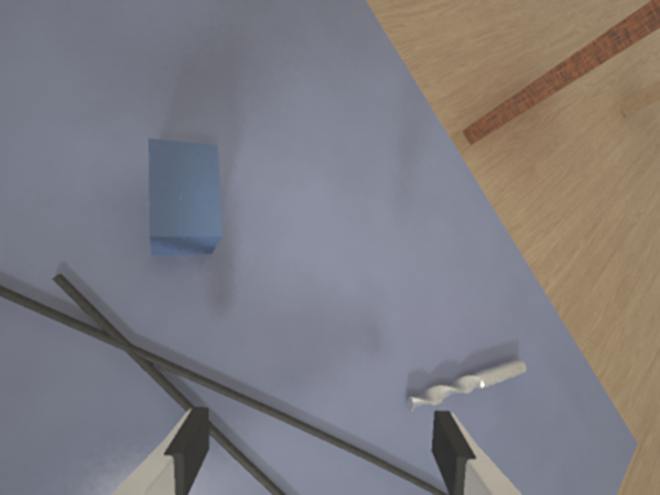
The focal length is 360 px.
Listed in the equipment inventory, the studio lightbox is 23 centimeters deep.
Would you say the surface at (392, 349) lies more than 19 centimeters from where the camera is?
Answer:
yes
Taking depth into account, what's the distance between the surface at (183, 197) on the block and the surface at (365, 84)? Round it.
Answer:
around 19 centimeters
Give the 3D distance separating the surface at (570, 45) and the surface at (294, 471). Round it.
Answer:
around 280 centimeters
